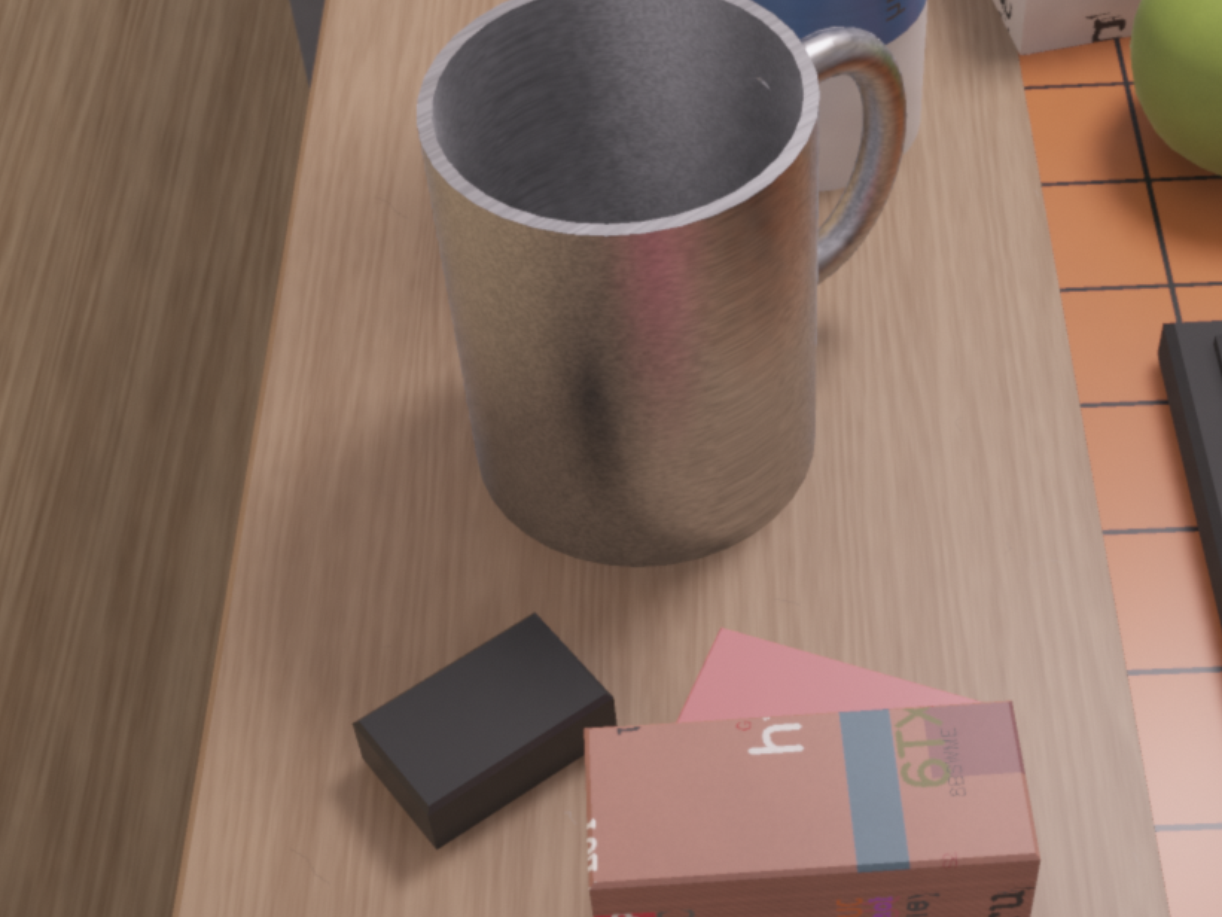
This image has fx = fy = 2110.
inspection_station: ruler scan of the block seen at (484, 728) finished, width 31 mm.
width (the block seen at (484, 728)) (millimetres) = 31
